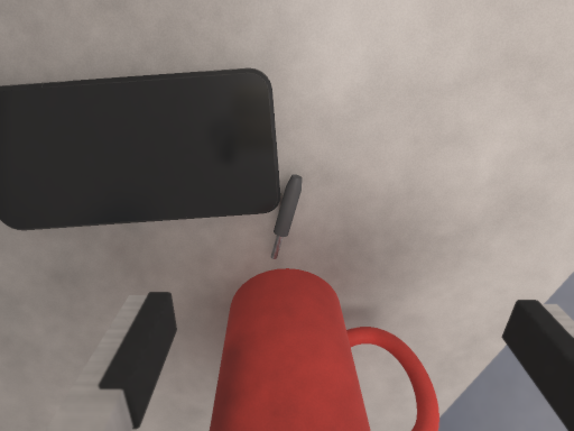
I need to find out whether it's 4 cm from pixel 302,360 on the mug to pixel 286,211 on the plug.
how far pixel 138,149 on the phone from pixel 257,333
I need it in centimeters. 11 cm
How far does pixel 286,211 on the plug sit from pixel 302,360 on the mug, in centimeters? 8 cm
